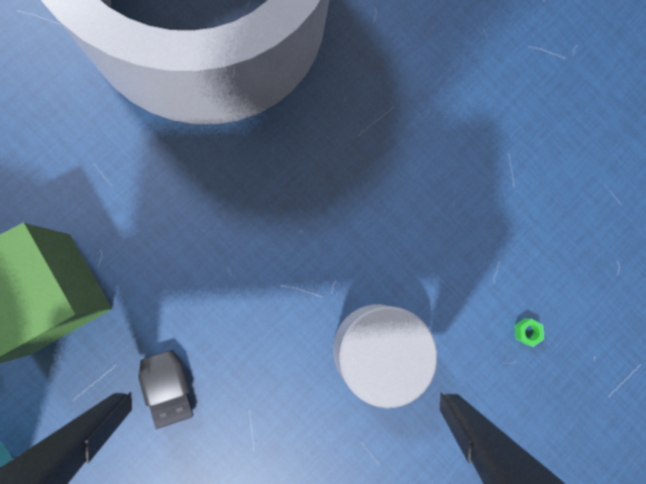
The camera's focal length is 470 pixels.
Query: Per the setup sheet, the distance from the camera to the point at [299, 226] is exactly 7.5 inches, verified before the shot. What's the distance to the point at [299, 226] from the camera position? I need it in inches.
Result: 7.5
